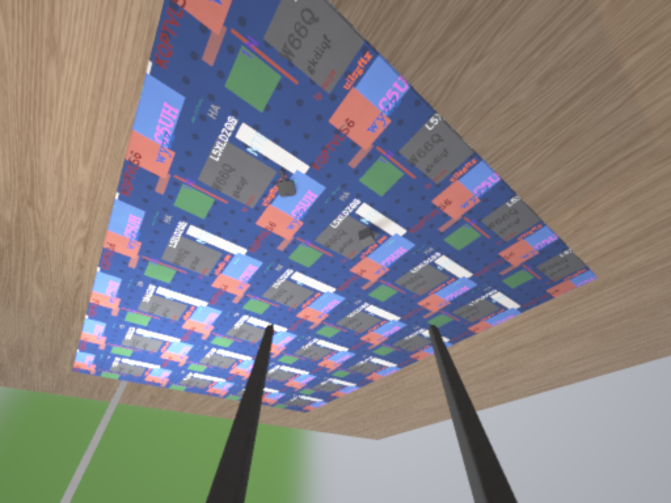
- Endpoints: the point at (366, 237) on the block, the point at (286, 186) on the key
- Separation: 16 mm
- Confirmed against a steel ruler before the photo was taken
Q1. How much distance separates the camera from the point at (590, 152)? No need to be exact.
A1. About 128 centimetres

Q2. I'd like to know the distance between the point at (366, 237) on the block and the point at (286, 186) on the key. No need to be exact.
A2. 16 mm can't be right. It looks like about 16 centimetres.

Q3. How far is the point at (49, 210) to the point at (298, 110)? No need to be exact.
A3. About 179 centimetres

